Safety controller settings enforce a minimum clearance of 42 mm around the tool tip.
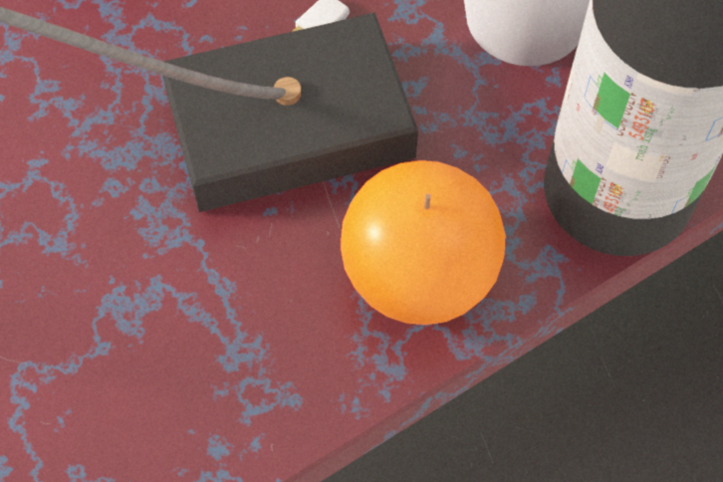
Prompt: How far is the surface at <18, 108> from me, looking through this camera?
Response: 680 mm

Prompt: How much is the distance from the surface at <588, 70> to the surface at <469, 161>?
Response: 131 mm

